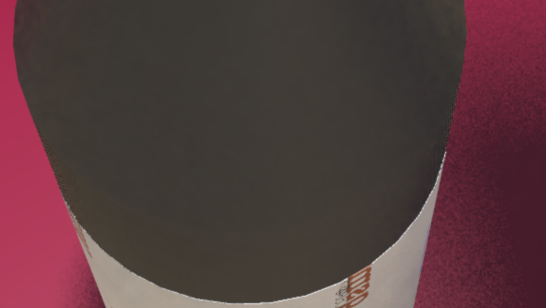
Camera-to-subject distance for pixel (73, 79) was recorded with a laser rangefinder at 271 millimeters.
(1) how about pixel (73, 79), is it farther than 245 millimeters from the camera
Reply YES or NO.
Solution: YES
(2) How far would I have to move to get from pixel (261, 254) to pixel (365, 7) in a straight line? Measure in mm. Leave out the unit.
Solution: 58
